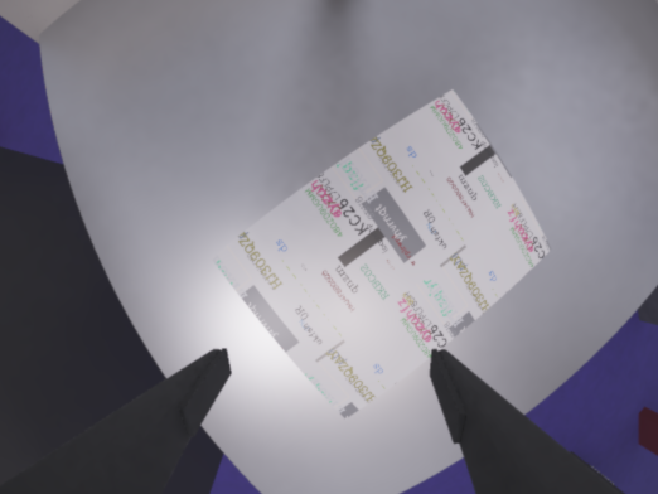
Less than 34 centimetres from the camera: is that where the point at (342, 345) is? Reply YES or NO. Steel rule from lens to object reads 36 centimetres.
NO
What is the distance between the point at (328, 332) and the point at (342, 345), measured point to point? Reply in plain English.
Measured in 3D, the distance from the point at (328, 332) to the point at (342, 345) is 2.3 centimetres.
